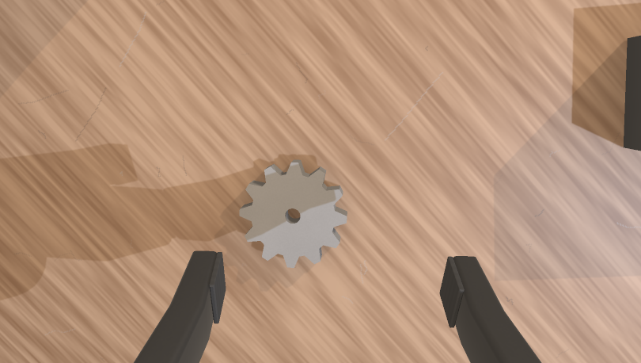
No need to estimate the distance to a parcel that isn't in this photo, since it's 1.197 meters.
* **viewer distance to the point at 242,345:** 0.276 meters
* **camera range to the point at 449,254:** 0.258 meters
